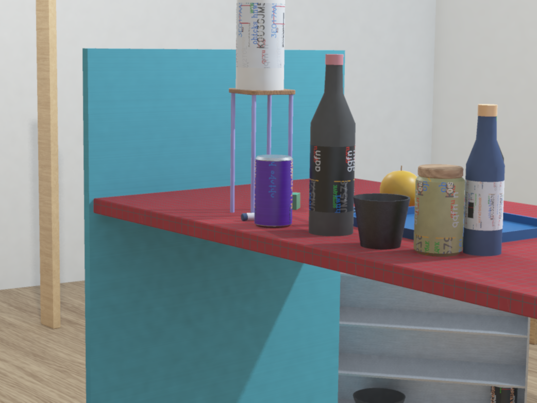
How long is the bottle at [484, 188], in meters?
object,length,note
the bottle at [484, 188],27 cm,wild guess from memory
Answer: 0.23 m
